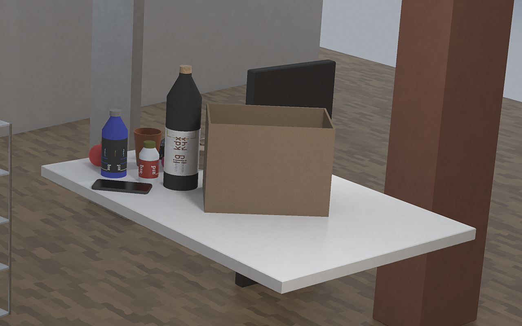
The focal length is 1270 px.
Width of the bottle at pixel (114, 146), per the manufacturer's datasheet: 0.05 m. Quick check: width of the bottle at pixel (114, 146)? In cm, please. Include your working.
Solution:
True size ≈ 5.0 cm (given)
Answer: 5.0 cm
